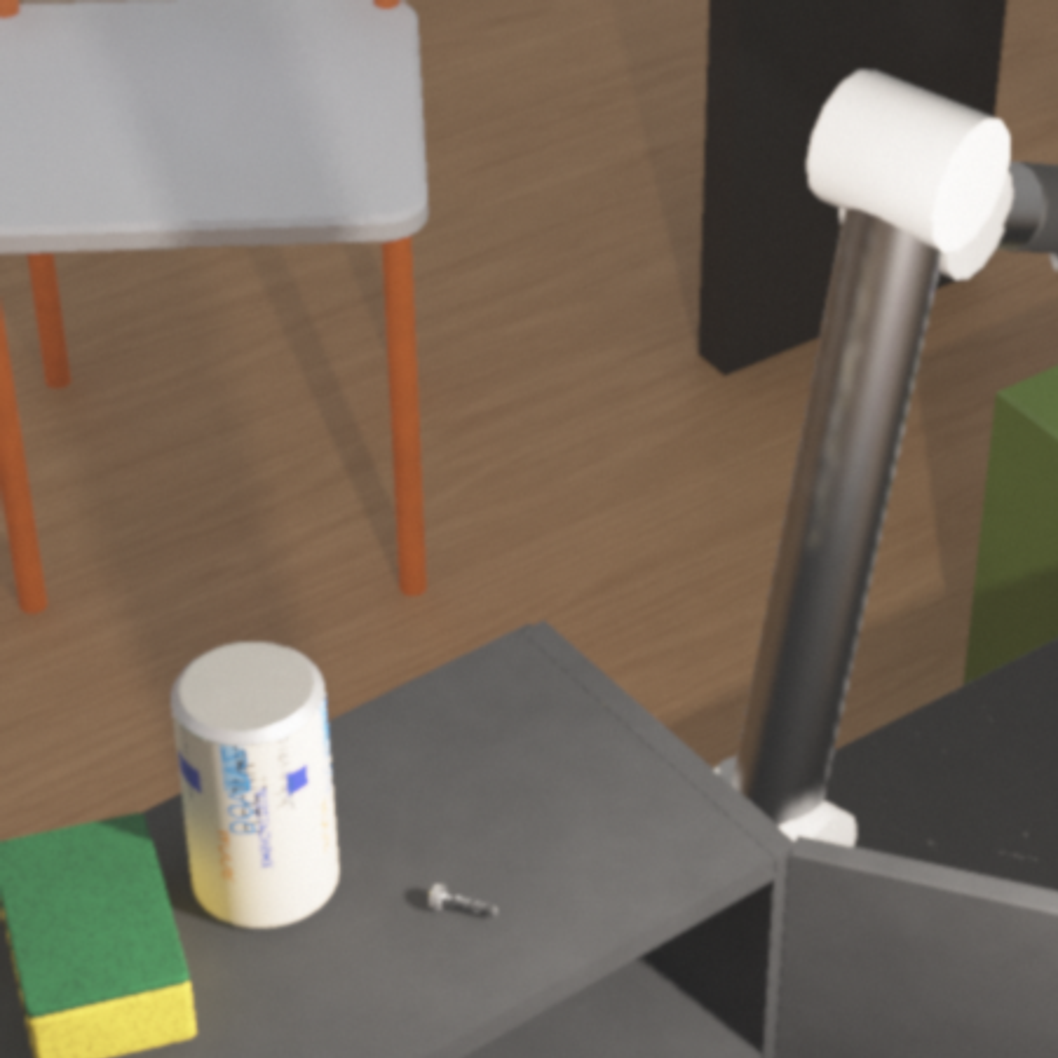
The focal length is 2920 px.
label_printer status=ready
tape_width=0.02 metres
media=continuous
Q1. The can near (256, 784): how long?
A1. Probably 0.13 metres.

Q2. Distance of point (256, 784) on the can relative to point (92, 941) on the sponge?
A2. Roughly 0.1 metres in a straight line.

